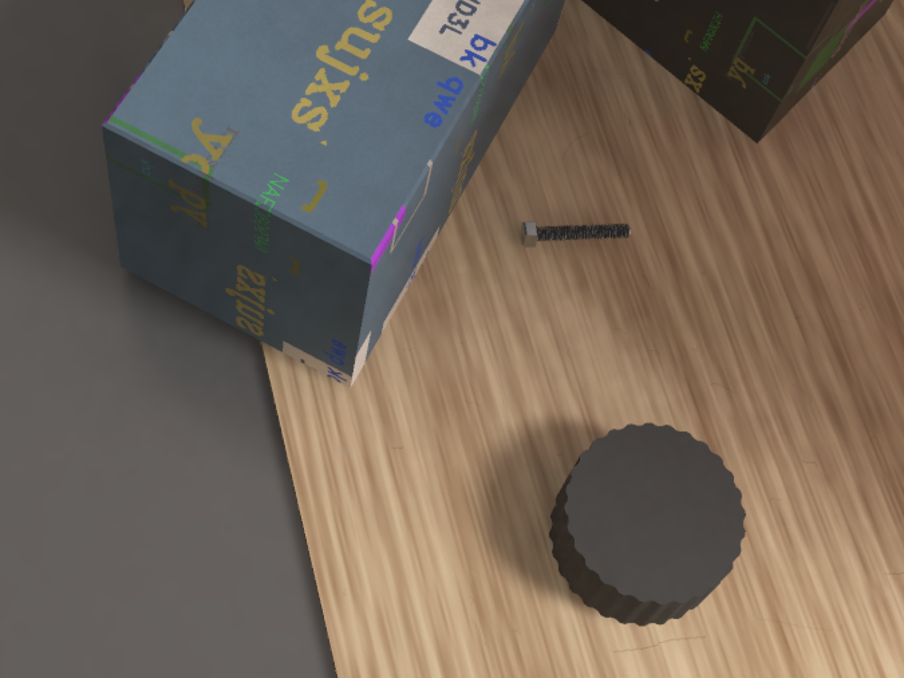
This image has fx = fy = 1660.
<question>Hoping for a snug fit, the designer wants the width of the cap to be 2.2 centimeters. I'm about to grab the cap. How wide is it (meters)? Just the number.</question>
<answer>0.044</answer>
